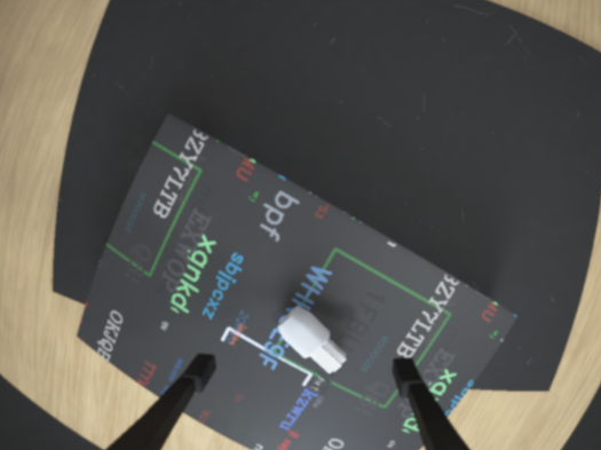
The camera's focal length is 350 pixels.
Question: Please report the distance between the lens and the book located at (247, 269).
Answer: Along the camera's viewing axis, the book located at (247, 269) is 17.6 cm out.

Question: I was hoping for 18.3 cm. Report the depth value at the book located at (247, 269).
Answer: The book located at (247, 269) sits 17.6 cm from the camera.

